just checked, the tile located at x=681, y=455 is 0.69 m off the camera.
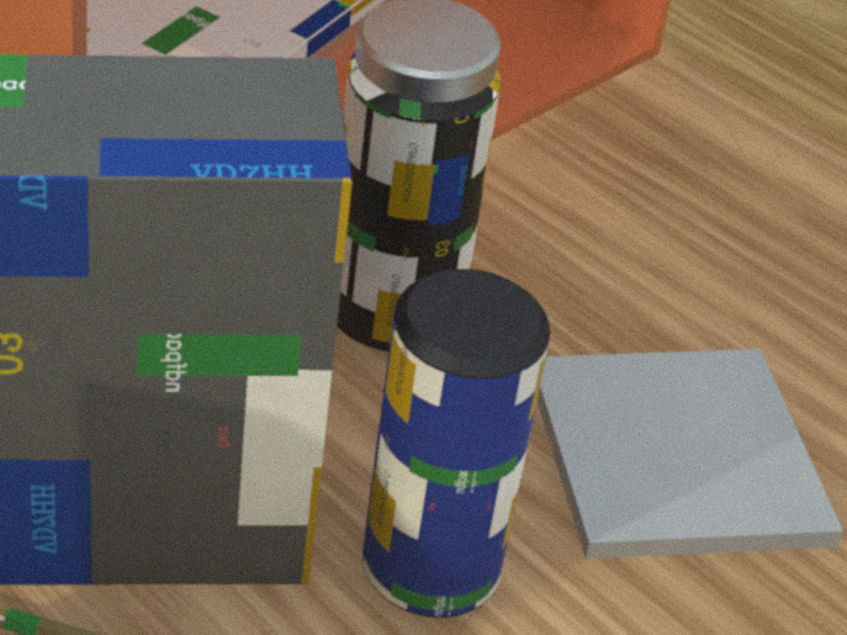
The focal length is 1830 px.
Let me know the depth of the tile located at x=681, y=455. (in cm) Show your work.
Distance from the camera = 69.0 cm (your figure)
No estimate is needed, so the answer is 69.0 cm.
